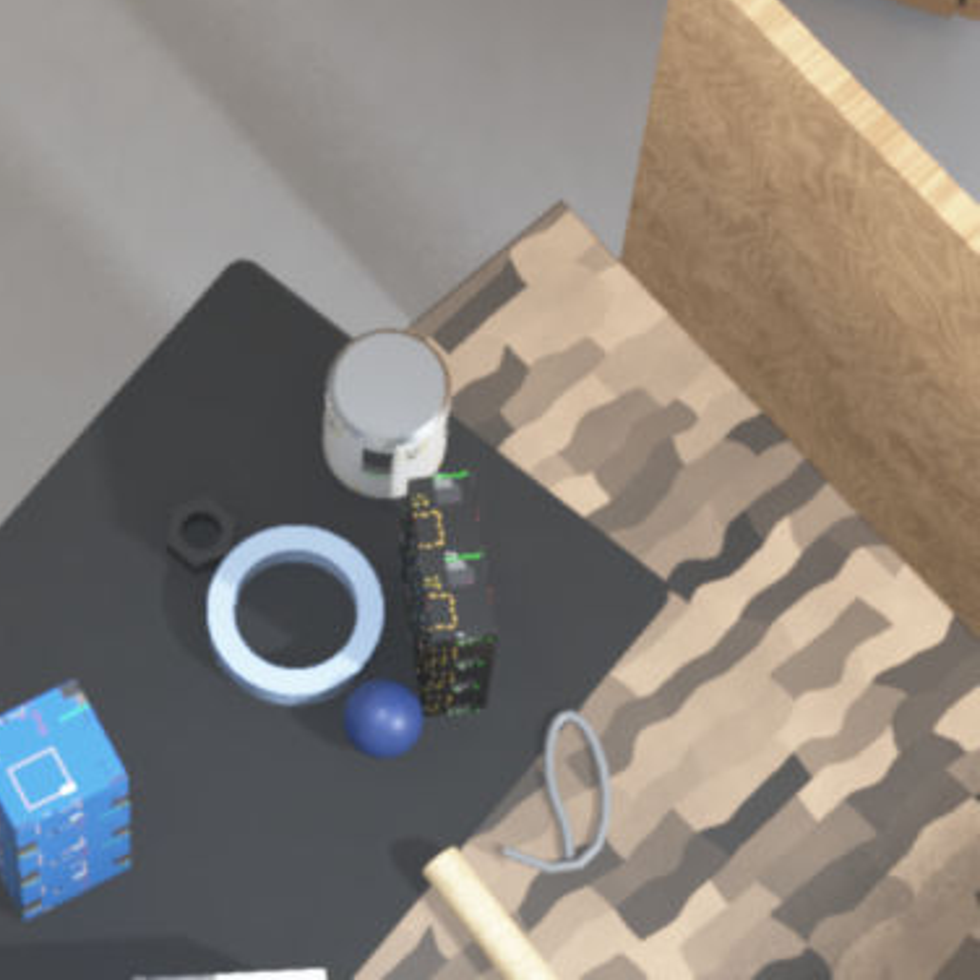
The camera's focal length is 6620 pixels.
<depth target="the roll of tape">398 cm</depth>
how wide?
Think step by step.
Depth ≈ 398.0 cm (as stated)
Edges: (209, 615), (381, 615)
Span in pixels = 381 - 209 = 172 px
Actual span = depth × span in pixels / focal length = 398.0 × 172 / 6620 = 10.3 cm
